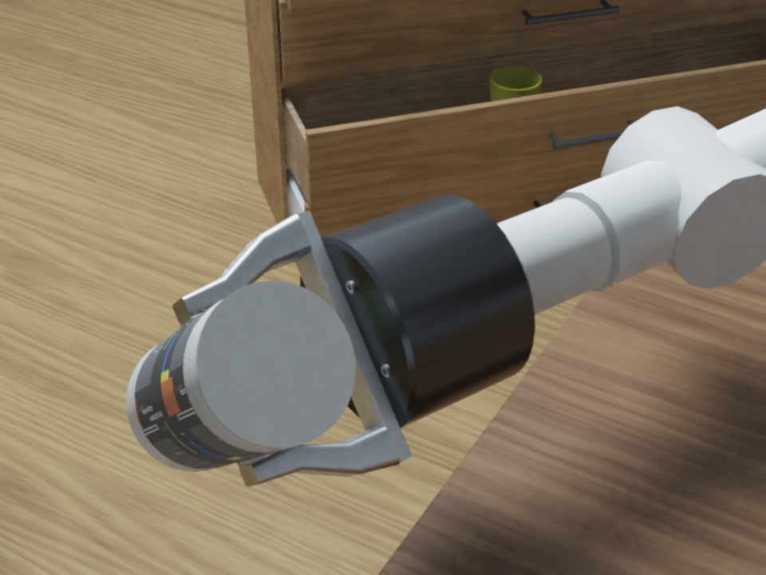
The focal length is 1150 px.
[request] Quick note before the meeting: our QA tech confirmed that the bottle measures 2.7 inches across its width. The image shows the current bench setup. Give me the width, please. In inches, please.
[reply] 2.7 inches
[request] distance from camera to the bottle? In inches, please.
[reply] 19 inches
